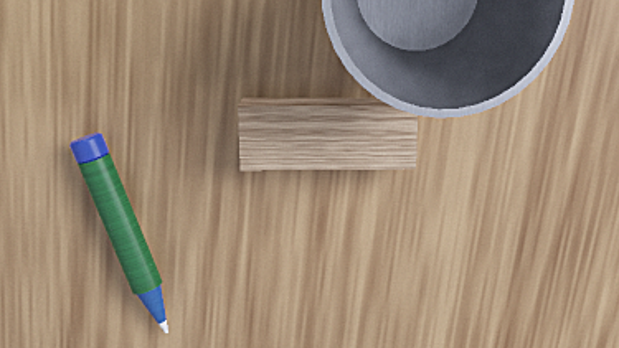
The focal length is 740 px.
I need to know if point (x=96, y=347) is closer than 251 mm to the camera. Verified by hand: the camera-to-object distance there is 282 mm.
no
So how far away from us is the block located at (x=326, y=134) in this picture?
about 244 mm
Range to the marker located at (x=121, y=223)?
about 258 mm
